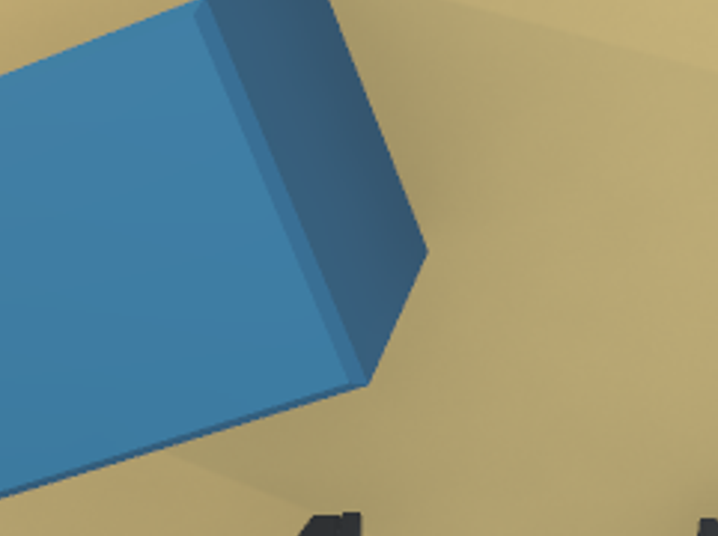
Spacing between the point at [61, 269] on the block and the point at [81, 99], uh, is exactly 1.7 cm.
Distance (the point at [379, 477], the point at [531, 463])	2.2 cm
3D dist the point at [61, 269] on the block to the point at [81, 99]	1.7 cm
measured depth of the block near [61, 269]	11.2 cm
